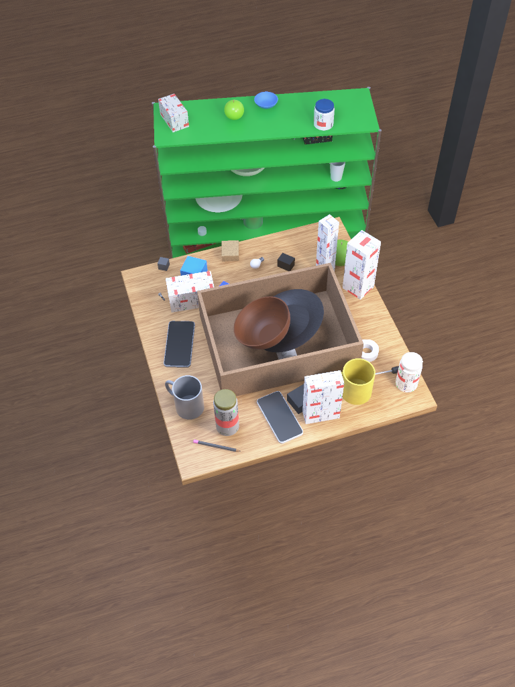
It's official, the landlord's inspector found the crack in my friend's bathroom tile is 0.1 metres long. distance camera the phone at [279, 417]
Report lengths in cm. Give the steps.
Real size ≈ 7.3 cm
Endpoints: (268, 423), (291, 410)
Apparent size = √((291 − 268)² + (423 − 410)²) = 26 px
Focal length ≈ 820 px
Distance = focal length × real size ÷ apparent size = 820 × 7.3 ÷ 26 = 230.2 cm
